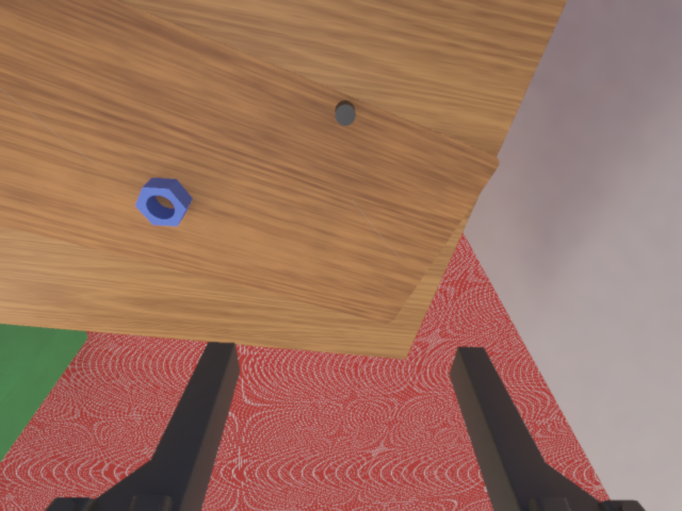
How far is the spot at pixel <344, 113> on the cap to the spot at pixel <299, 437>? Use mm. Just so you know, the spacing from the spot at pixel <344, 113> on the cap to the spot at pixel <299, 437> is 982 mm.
Measured in 3D, the distance from the spot at pixel <344, 113> on the cap to the spot at pixel <299, 437> is 982 mm.
